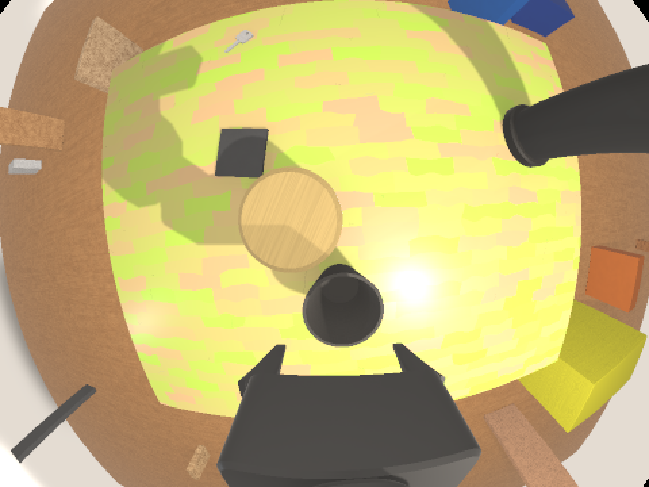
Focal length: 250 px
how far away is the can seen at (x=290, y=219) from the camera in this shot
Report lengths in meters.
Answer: 0.164 m.
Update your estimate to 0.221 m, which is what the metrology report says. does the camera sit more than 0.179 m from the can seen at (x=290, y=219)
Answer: Yes.
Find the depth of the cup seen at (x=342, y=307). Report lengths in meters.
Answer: 0.366 m.
